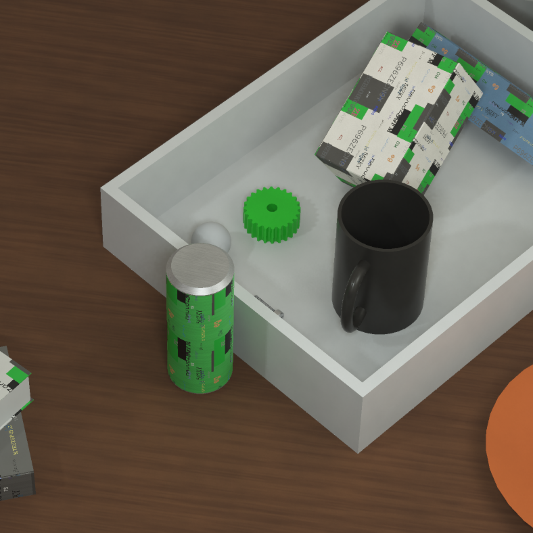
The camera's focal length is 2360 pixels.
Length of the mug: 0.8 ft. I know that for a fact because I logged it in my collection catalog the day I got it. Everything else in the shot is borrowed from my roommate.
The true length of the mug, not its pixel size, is 0.8 ft.
